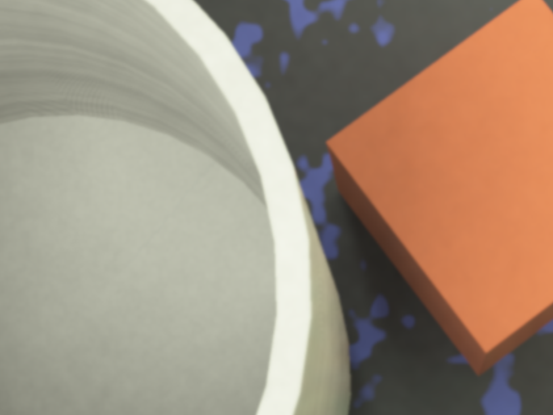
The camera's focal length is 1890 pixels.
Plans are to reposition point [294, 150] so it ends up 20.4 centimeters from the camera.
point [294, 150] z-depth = 26.6 centimeters
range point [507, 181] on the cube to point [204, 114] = 3.8 centimeters
